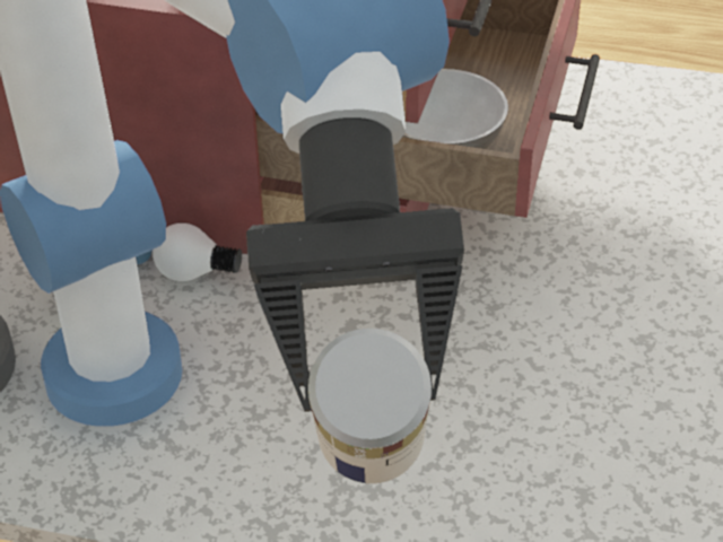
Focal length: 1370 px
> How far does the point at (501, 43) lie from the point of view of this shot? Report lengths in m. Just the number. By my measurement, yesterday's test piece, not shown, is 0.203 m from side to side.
1.533
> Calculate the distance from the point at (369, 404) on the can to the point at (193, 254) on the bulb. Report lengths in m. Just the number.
0.659
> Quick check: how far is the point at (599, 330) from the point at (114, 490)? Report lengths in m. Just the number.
0.487
